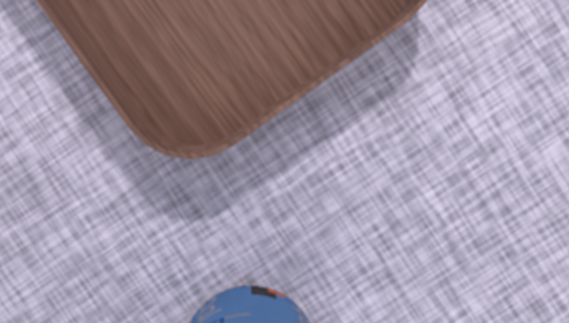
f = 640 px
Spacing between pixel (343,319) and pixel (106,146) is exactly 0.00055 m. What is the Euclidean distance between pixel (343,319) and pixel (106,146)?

About 0.145 m, going by the photo. Is 0.00055 m a typo?

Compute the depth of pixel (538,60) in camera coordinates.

The camera is 0.313 m from pixel (538,60).

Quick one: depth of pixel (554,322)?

0.334 m, roughly.

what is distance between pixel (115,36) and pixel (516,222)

About 0.216 m.

